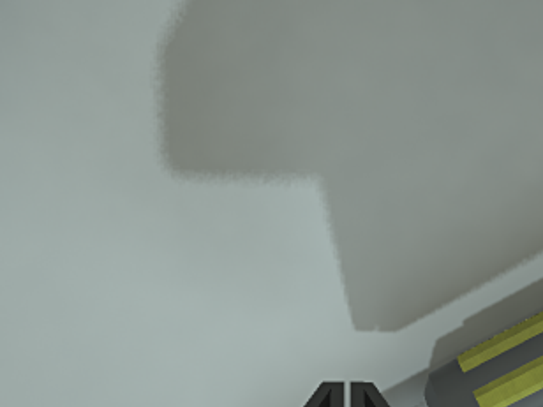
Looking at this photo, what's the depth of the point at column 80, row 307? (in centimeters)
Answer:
Its depth is about 16.5 cm.
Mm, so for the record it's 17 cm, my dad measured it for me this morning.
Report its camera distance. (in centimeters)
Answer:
The depth is 17 cm.
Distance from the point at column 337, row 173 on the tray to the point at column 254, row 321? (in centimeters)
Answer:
Straight line: 3.9 cm.
